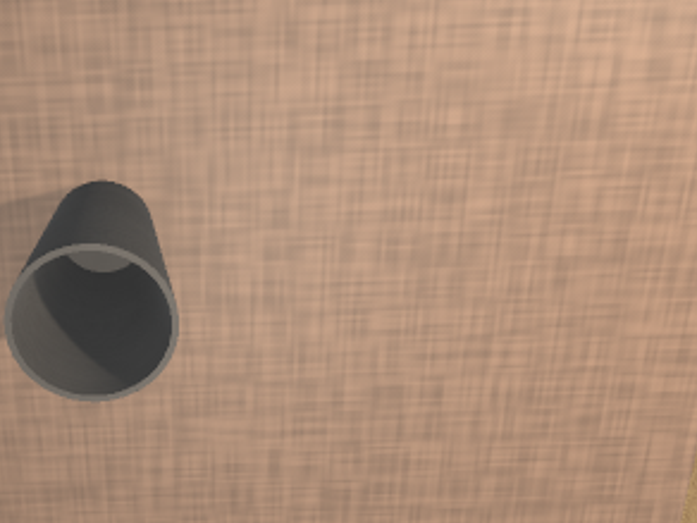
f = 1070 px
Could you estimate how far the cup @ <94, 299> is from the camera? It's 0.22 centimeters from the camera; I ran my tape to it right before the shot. It looks closer to 51.1 centimeters, so I'd double-check that 0.22 centimeters.
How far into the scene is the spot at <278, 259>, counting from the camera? 55.4 centimeters
